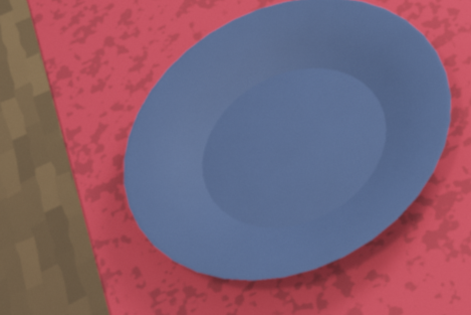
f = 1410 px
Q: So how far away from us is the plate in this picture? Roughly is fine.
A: 86 cm
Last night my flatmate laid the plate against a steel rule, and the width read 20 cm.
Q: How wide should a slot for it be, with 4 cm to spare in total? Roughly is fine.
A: 24 cm
